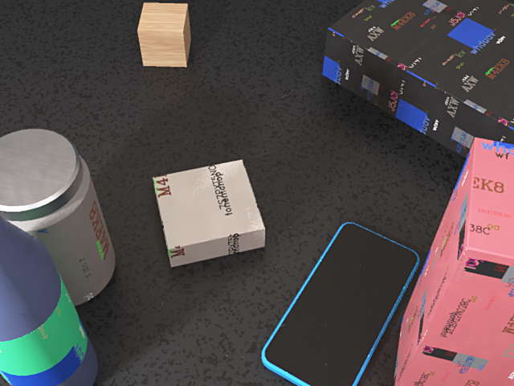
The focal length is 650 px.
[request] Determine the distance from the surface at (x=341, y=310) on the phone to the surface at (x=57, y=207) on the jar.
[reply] Straight-line distance, the surface at (x=341, y=310) on the phone to the surface at (x=57, y=207) on the jar: 22.5 centimetres.
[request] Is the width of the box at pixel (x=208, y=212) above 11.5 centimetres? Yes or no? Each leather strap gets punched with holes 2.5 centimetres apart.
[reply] no
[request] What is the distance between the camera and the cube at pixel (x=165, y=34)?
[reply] The distance from the camera to the cube at pixel (x=165, y=34) is 64.7 centimetres.
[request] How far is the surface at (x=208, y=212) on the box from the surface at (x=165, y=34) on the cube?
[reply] In the real scene, the surface at (x=208, y=212) on the box and the surface at (x=165, y=34) on the cube are separated by 21.6 centimetres, point to point.
